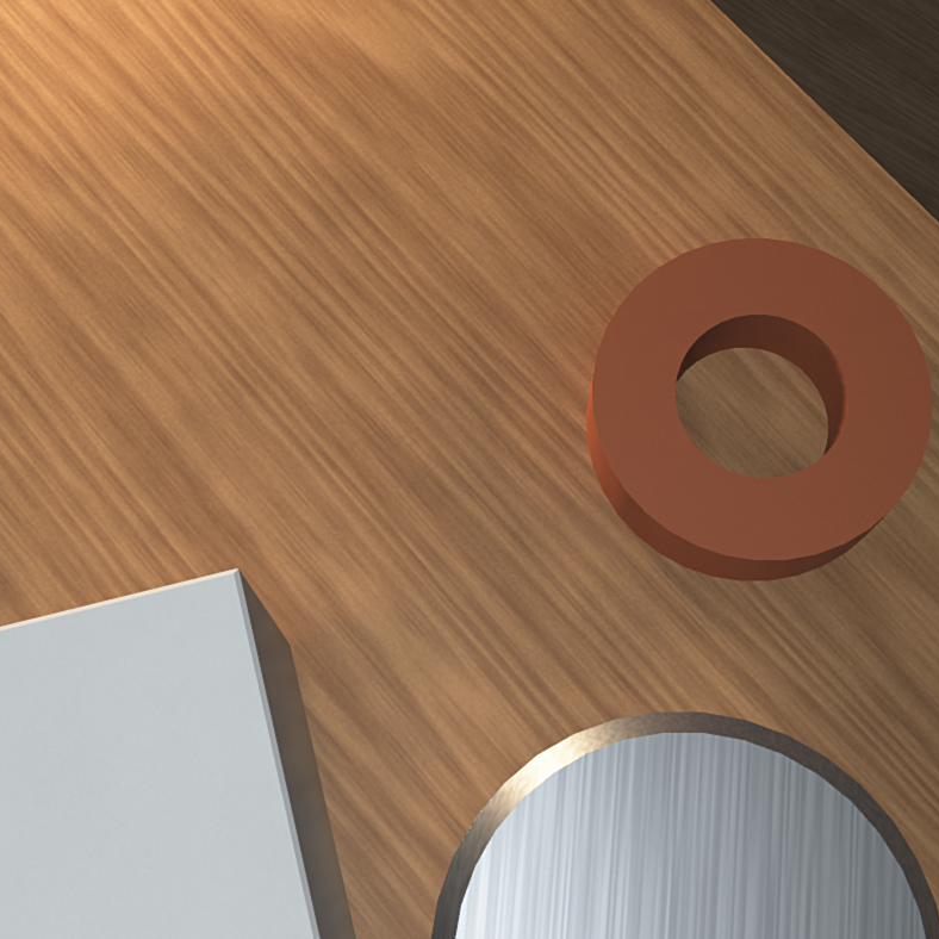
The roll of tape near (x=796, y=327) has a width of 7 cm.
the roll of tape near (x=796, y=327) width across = 7 cm
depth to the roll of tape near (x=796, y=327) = 34 cm
